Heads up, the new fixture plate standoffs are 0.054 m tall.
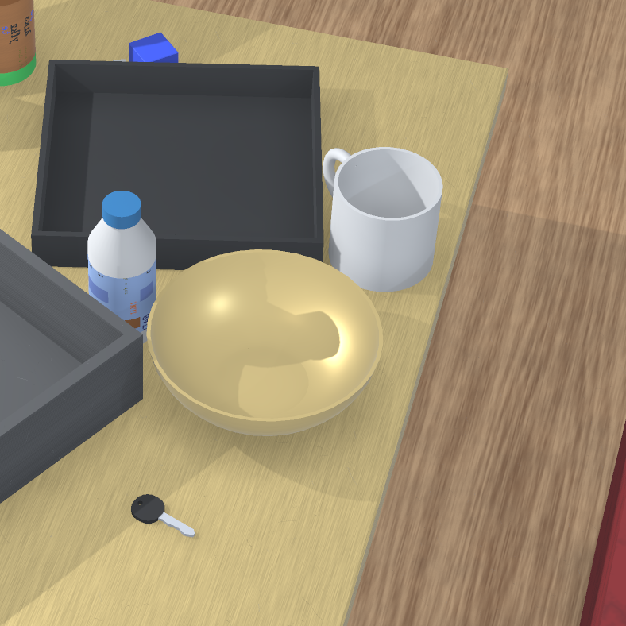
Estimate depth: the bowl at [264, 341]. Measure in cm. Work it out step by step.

Physical span ≈ 18.4 cm
Edges: (148, 342), (382, 342)
Span in pixels = 382 - 148 = 234 px
Focal length ≈ 2260 px
Depth = focal length × physical span / span in pixels = 2260 × 18.4 / 234 = 177.7 cm
